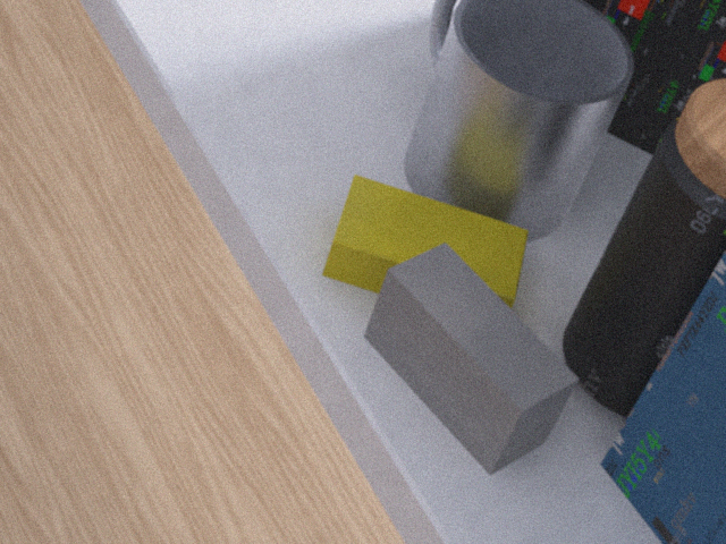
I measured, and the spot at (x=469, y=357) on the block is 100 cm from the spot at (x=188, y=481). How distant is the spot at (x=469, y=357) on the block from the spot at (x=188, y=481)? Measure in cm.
100
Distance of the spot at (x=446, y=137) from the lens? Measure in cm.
67.1
